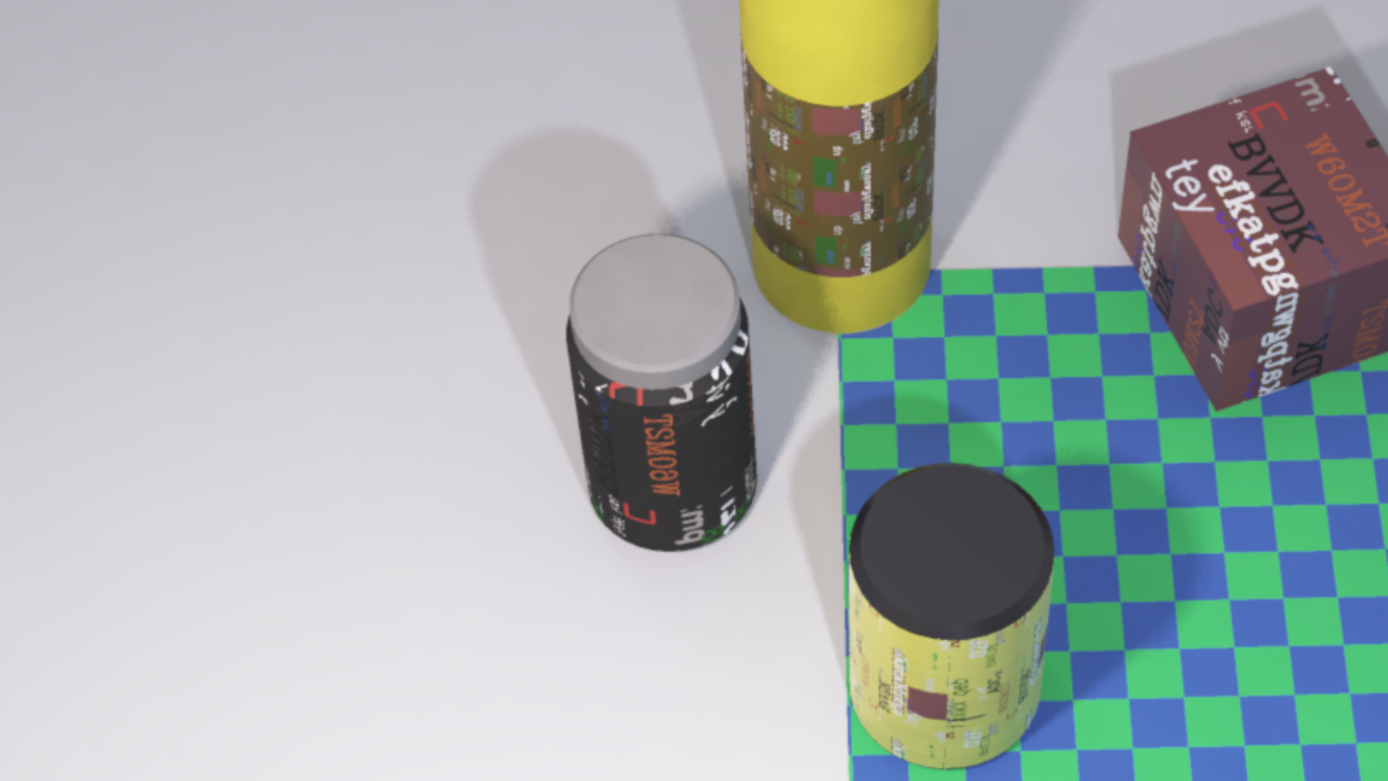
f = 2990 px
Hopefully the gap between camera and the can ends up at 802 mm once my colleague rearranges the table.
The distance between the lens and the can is 1057 mm.
